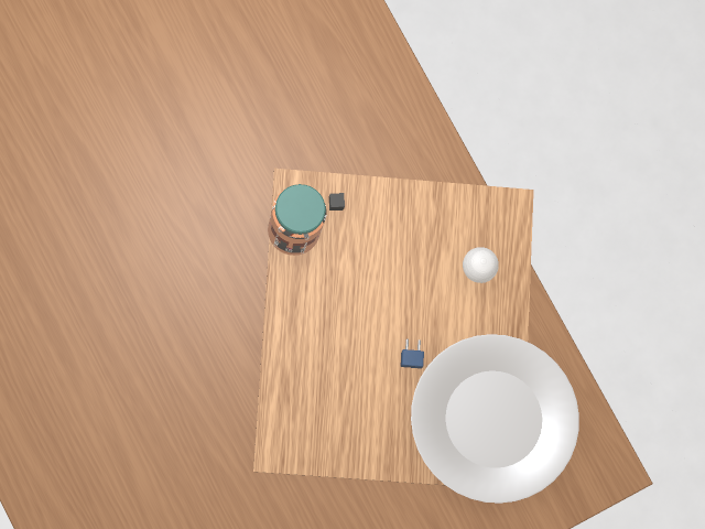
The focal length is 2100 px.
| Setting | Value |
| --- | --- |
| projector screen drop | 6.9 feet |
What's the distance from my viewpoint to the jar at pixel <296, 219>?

About 10.4 feet.

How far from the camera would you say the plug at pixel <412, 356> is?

About 10.8 feet.

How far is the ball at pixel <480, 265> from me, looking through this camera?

About 10.8 feet.

